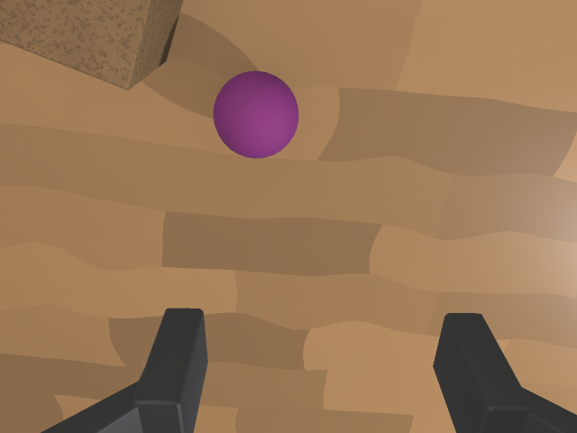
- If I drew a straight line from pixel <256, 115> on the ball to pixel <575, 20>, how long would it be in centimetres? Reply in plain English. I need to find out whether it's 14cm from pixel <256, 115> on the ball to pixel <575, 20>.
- Roughly 17 centimetres in a straight line.
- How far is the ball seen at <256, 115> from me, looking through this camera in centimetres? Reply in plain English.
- It's roughly 21 centimetres from the lens.
